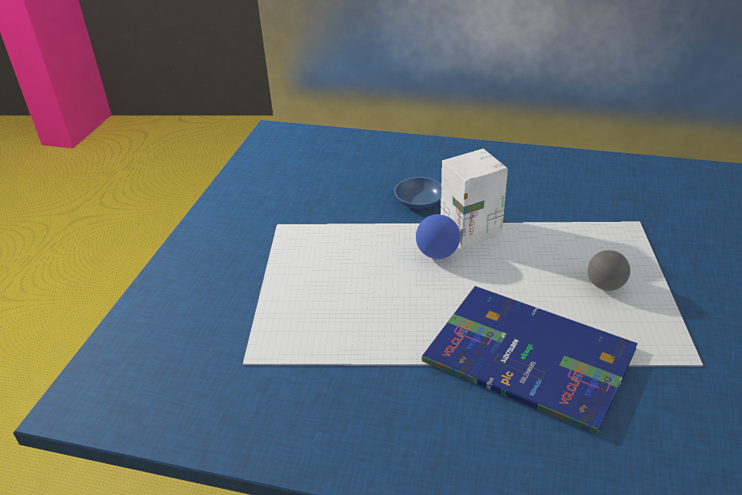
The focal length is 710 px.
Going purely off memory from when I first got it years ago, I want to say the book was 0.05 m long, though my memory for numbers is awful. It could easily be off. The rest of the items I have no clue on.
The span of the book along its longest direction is 0.23 m.
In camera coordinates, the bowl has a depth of 1.22 m.
